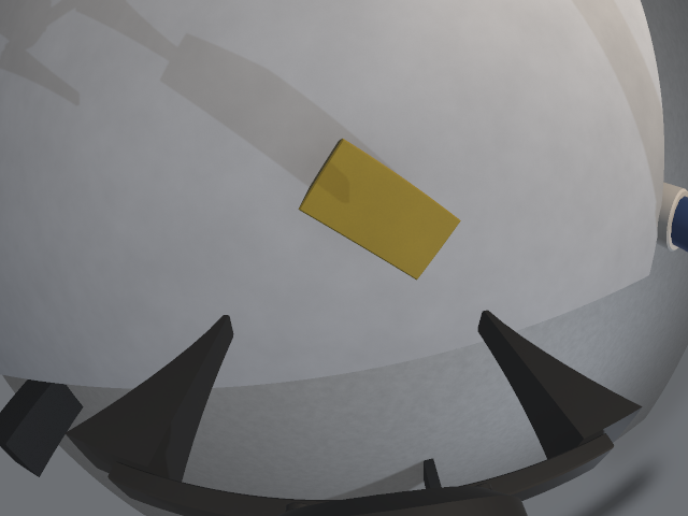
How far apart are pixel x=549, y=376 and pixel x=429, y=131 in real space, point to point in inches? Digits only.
6.8
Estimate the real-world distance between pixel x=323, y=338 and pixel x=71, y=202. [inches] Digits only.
10.9
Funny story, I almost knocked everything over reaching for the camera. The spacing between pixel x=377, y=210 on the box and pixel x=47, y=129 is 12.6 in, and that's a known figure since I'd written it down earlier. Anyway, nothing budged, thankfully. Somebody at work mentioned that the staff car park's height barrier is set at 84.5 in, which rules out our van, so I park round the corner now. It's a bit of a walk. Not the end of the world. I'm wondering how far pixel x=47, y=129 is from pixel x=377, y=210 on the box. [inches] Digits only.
12.6
